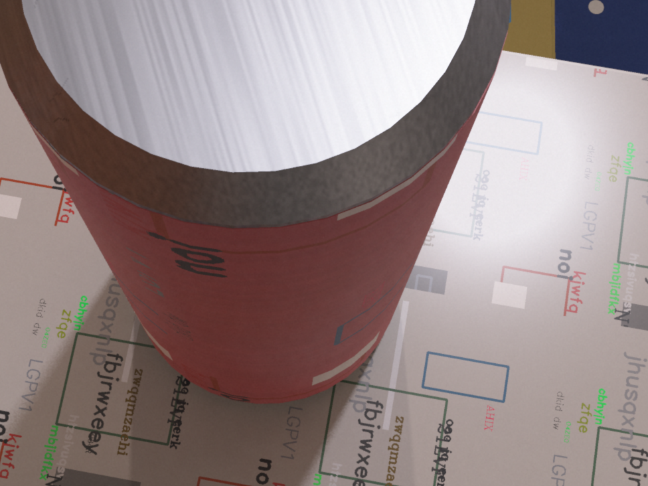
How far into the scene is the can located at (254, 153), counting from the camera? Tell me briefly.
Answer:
Roughly 116 millimeters from the viewpoint.
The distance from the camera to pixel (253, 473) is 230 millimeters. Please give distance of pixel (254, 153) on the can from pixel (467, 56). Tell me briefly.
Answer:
Straight line: 22 millimeters.
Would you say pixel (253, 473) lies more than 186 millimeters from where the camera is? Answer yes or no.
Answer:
yes
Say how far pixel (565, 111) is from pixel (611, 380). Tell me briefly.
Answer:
I get 55 millimeters.
